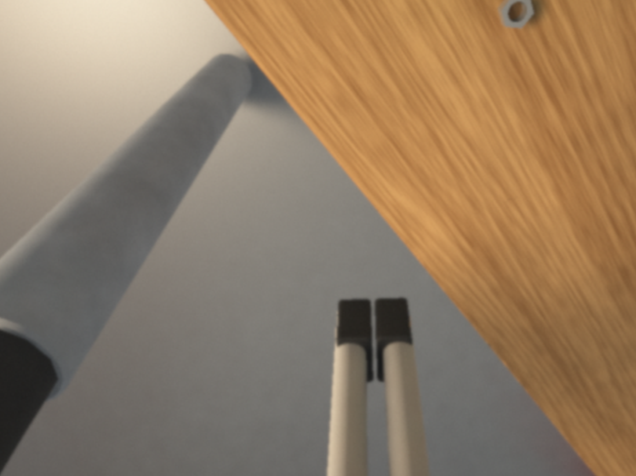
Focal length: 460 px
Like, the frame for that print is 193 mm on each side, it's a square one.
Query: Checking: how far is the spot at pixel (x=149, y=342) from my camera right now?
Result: About 1355 mm.
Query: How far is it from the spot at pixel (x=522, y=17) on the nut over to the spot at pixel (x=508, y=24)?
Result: About 7 mm.
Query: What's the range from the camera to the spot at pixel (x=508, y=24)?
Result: About 202 mm.
